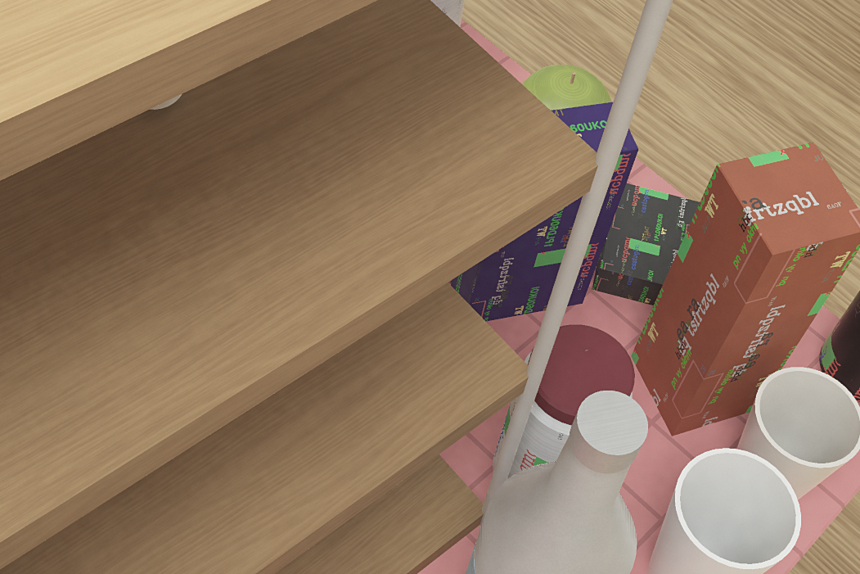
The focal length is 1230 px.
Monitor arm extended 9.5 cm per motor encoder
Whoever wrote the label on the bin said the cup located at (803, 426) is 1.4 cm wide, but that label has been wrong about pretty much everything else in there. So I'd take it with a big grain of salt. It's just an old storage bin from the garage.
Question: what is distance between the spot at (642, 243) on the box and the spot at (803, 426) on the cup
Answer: 17.9 cm

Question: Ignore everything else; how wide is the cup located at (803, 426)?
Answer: 7.1 cm

